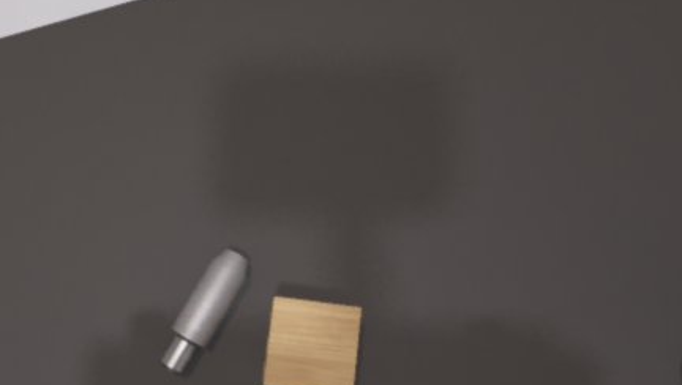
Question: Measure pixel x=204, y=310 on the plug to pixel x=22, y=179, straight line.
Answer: 9.6cm

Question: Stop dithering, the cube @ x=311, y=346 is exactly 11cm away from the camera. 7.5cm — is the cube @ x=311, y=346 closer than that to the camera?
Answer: no

